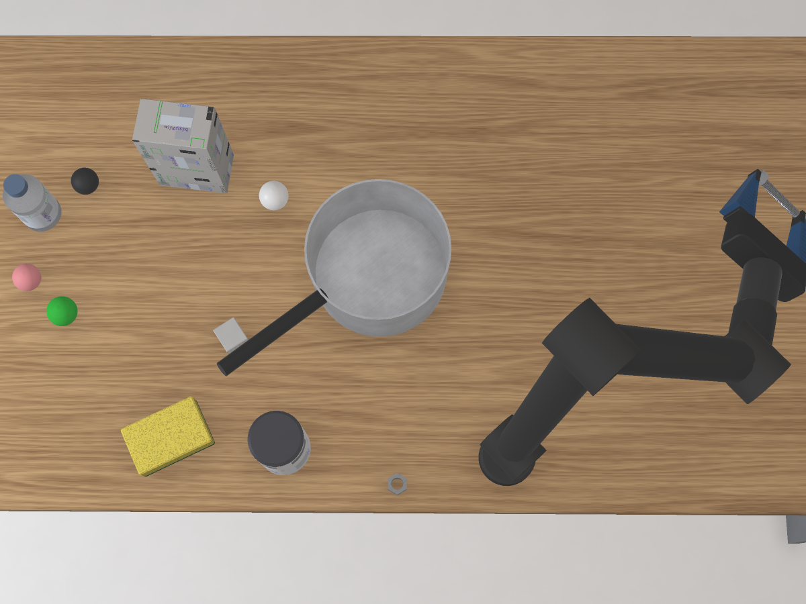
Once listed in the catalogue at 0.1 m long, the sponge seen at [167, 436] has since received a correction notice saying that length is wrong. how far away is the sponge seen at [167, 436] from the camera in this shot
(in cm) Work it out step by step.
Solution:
Actual size ≈ 11.1 cm
Edge pixels: (130, 454), (204, 419)
Size in pixels = √((204 − 130)² + (454 − 419)²) = 82 px
Focal length ≈ 1140 px
Depth = focal length × actual size / size in pixels = 1140 × 11.1 / 82 = 154.3 cm
